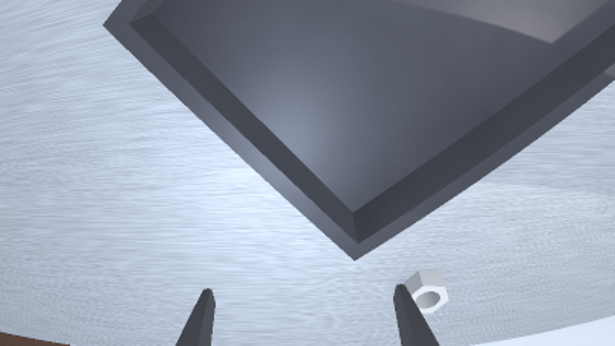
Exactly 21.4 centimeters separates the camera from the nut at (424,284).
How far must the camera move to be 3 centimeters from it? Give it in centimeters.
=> It works out to 18.4 centimeters.
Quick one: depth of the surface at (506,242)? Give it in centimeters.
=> That's 21.4 centimeters.
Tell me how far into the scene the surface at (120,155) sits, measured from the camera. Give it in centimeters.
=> The depth is 18.4 centimeters.
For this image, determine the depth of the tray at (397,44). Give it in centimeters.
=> Depth: 15.4 centimeters.
